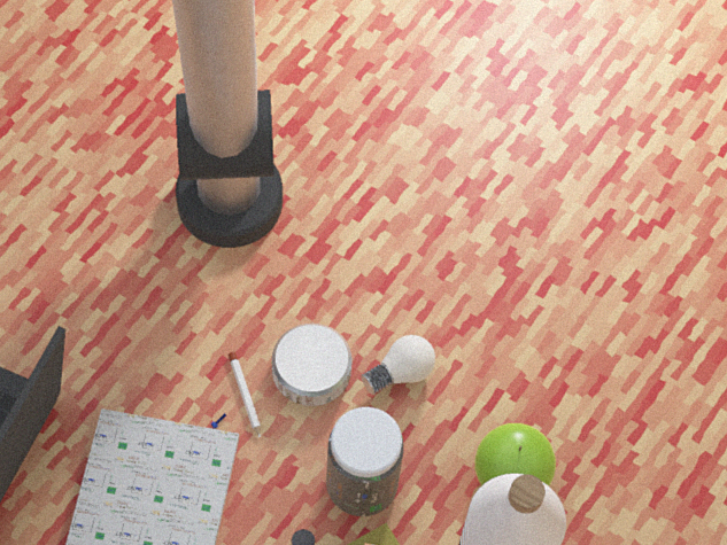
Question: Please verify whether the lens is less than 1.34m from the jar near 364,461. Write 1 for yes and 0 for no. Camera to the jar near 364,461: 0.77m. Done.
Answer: 1

